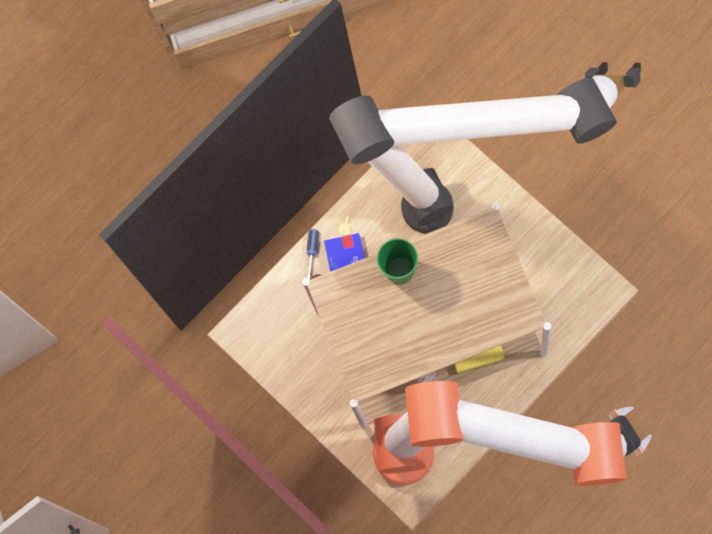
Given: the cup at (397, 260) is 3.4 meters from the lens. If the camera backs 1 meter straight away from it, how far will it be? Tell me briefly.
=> Going by the figure you gave, it's 4.4 meters.
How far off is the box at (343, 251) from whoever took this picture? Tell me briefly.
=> The depth is 3.66 meters.
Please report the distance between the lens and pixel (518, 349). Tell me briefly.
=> 3.61 meters from the camera.
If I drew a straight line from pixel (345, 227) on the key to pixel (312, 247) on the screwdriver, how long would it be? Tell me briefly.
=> I get 0.08 meters.
